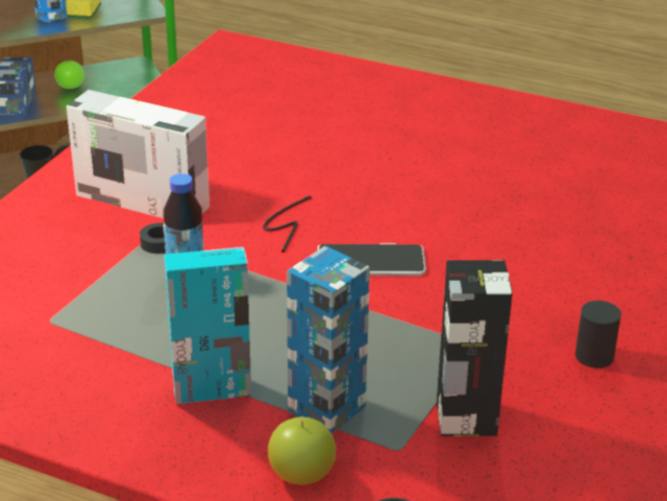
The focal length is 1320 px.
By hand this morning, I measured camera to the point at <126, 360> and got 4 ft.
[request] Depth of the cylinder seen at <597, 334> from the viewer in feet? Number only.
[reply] 3.9
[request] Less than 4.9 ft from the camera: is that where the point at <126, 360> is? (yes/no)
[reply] Yes.
